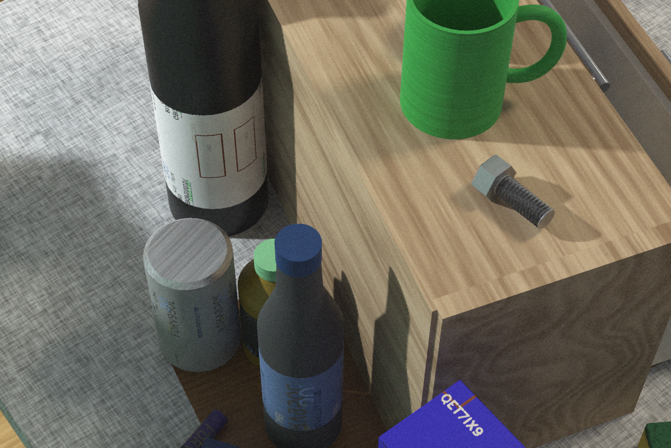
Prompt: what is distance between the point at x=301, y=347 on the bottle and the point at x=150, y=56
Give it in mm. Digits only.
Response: 257

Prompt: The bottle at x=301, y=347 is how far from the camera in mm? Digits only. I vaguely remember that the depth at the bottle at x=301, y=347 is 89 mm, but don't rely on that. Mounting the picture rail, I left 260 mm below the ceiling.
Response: 852

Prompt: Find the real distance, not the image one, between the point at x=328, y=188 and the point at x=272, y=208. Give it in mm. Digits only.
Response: 191

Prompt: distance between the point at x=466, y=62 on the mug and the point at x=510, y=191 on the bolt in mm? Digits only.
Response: 86

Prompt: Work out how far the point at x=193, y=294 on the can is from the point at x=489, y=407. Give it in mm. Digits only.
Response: 227

